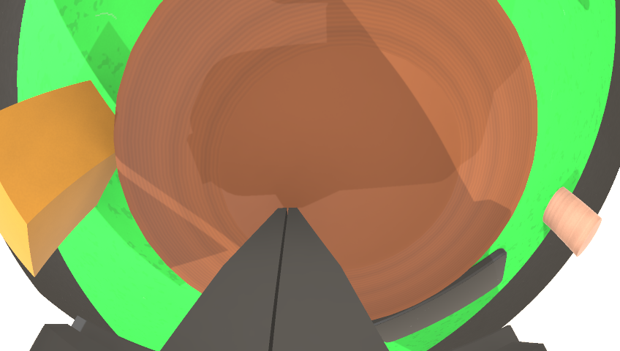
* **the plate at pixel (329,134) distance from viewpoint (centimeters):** 8.7
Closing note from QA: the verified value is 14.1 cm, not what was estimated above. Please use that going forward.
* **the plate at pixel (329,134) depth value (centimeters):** 14.1
